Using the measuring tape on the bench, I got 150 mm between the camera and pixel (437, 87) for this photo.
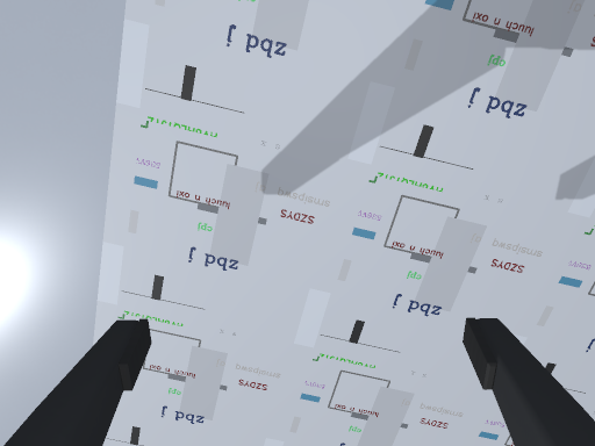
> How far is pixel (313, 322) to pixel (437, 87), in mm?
88 millimeters.
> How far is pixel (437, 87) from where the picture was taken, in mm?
150 millimeters.
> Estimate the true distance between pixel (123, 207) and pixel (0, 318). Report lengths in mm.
67 millimeters.
